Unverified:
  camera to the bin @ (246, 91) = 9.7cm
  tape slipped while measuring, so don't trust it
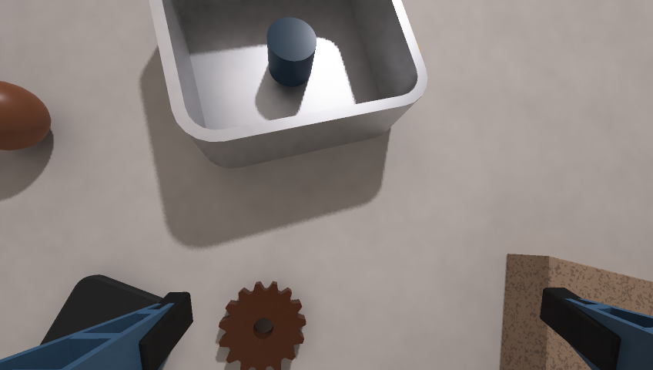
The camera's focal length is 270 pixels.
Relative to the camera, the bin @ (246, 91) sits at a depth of 22.3cm.
